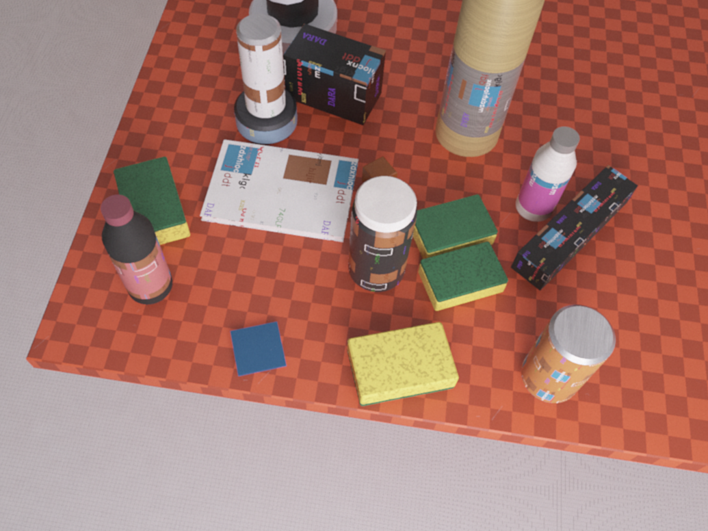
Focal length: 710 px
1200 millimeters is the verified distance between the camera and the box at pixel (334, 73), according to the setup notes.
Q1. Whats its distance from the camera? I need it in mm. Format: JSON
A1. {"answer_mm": 1200}

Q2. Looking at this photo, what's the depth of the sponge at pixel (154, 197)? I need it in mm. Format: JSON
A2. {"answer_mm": 1128}

